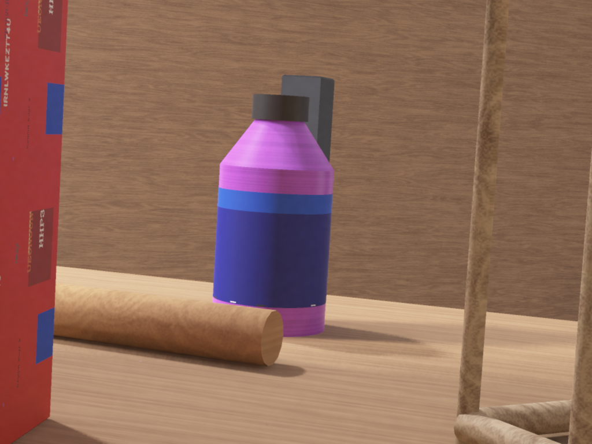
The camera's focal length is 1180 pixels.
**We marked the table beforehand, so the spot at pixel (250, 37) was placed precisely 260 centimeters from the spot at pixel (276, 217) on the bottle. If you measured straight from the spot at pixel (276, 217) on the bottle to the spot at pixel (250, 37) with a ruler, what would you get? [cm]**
Taking depth into account, the spot at pixel (276, 217) on the bottle and the spot at pixel (250, 37) are 260 cm apart.

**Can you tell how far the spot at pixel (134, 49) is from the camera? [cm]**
The z-distance from the camera to the spot at pixel (134, 49) is 289.5 cm.

